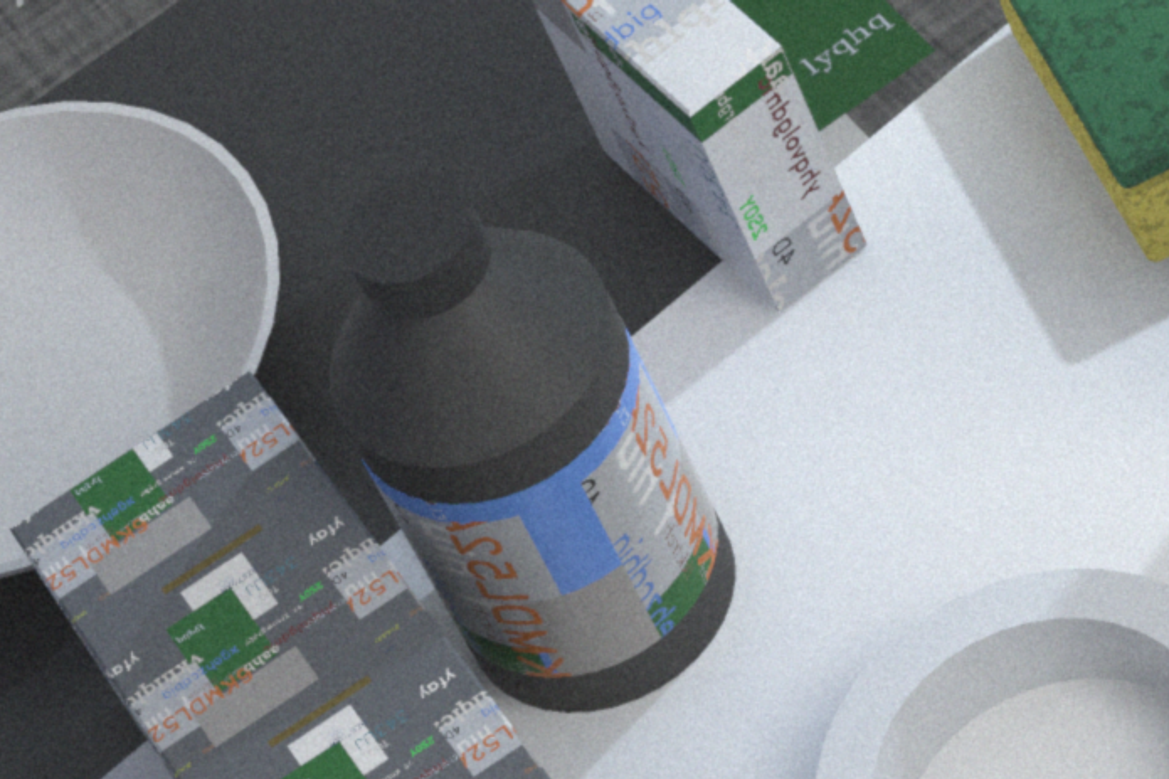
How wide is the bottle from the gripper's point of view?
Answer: Around 6 centimeters across.
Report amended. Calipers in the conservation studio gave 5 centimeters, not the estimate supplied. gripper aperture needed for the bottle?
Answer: The answer is 5 centimeters.
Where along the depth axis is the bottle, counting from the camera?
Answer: 101 centimeters.
